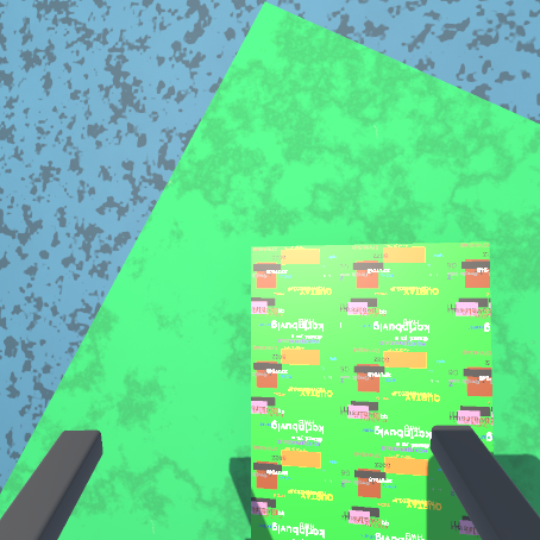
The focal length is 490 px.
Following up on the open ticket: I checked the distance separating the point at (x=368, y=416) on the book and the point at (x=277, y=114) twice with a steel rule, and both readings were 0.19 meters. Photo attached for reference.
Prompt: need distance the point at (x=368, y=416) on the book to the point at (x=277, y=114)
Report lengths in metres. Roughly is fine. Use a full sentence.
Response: As the crow flies, the point at (x=368, y=416) on the book to the point at (x=277, y=114) is 0.19 meters.

